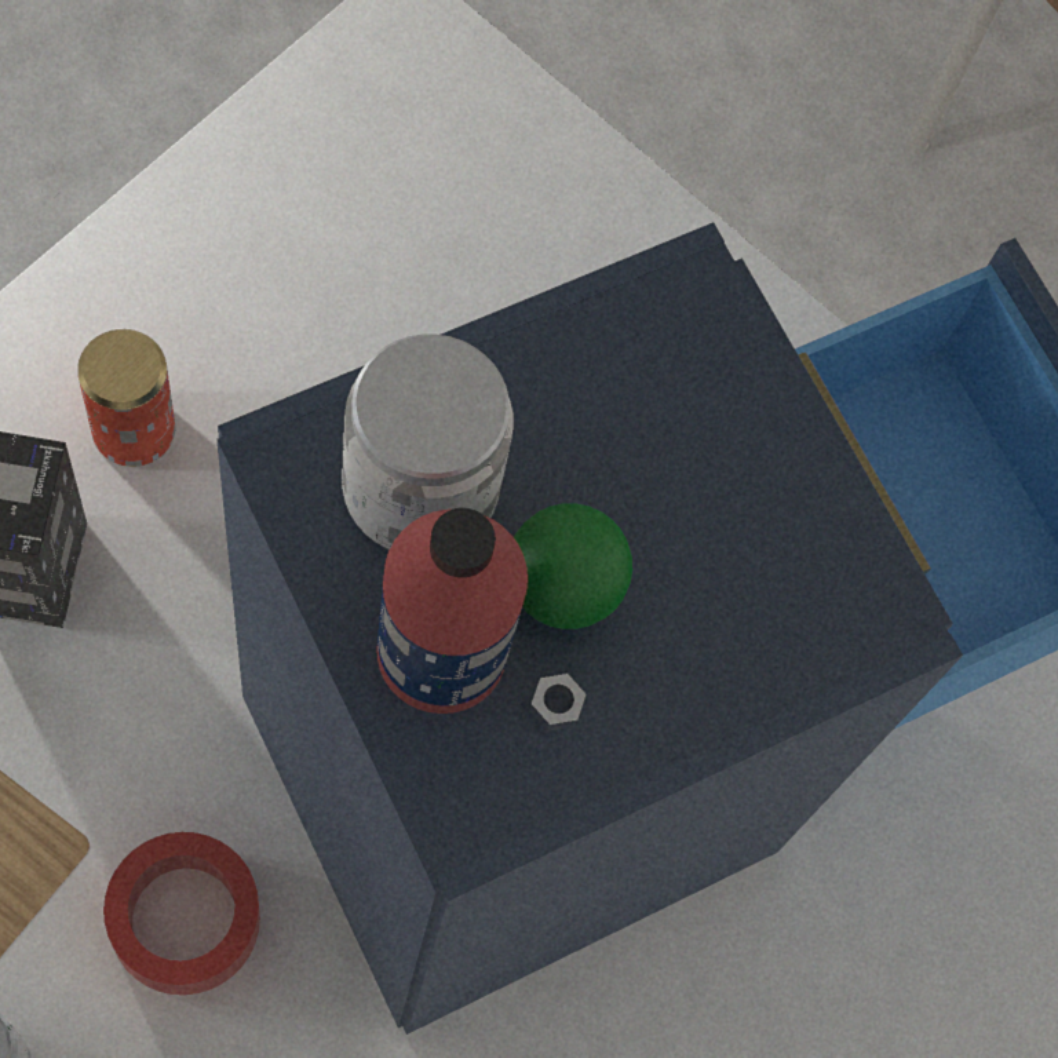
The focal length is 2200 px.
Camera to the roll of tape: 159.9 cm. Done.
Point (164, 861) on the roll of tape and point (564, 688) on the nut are 53.9 cm apart.
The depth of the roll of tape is 159.9 cm.
